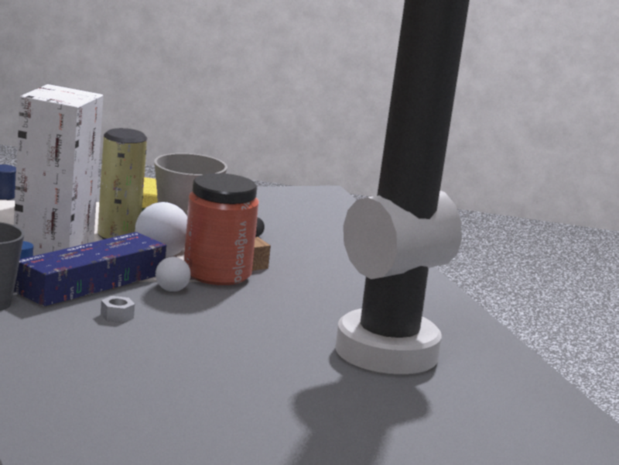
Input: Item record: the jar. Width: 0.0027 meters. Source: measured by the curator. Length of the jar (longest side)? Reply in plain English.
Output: About 0.13 meters, I think.
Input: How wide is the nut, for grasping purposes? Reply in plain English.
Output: Something like 0.04 meters.
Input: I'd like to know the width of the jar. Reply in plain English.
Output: Roughly 0.08 meters. The 0.0027 meters figure must have the wrong number or unit.
